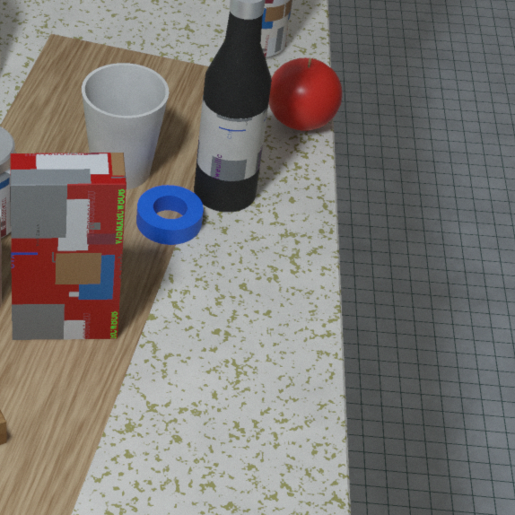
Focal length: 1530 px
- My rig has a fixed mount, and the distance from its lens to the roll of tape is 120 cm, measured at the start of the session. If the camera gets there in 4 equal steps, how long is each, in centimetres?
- 30 cm
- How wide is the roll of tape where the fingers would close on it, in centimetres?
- around 5 cm
